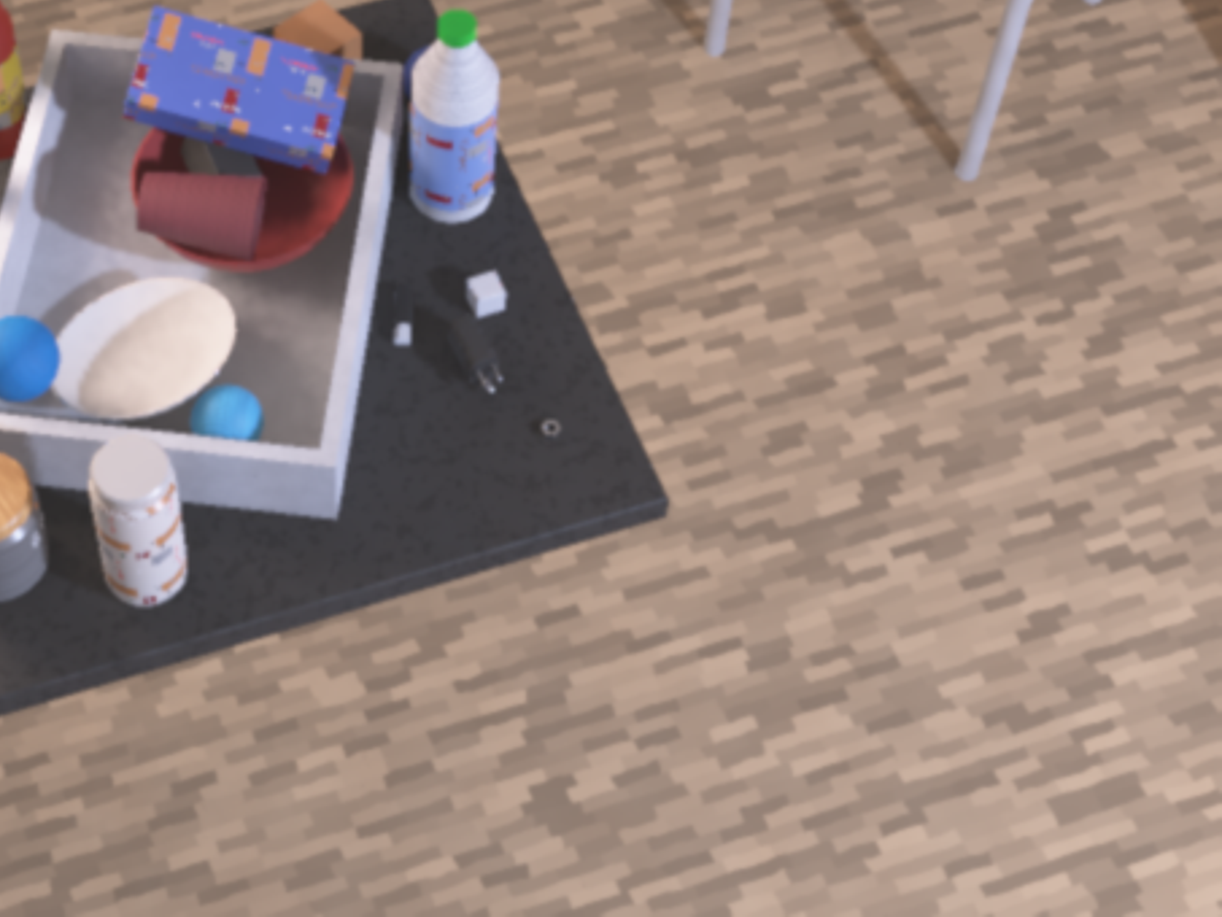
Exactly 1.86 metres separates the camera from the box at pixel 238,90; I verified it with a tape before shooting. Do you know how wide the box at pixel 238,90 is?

Approximately 0.09 metres

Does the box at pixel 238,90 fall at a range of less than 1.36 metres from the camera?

No

